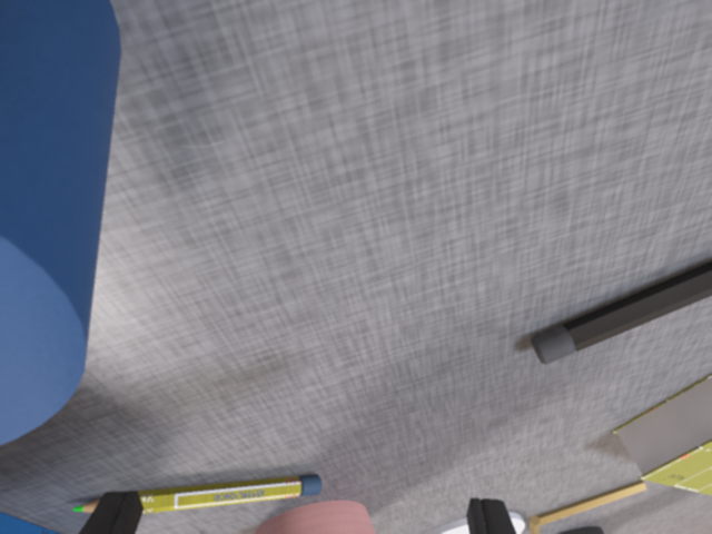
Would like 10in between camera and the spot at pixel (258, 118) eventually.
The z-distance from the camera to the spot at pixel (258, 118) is 4.2in.
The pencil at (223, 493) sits 8.3in from the camera.
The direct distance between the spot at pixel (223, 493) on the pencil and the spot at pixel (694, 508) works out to 17.9in.
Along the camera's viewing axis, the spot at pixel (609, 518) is 16.7in out.
